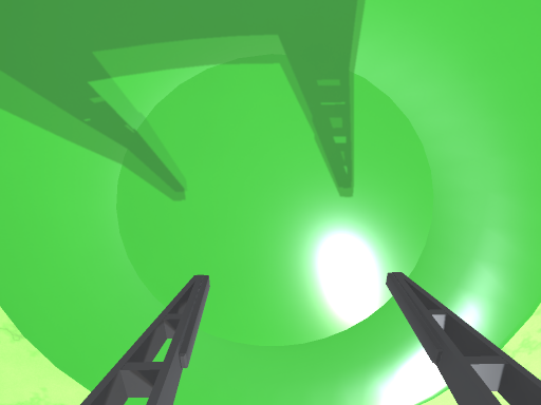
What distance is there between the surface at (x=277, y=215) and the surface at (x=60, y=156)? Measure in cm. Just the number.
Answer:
8.4
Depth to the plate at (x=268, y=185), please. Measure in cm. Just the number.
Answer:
12
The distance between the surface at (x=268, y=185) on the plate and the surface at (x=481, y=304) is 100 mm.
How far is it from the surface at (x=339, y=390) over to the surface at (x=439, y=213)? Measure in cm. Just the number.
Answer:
9.3
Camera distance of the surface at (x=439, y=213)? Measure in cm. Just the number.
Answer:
11.6
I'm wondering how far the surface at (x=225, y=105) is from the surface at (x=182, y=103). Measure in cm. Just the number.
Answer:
1.5
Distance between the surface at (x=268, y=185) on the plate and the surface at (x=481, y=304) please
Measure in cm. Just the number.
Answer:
10
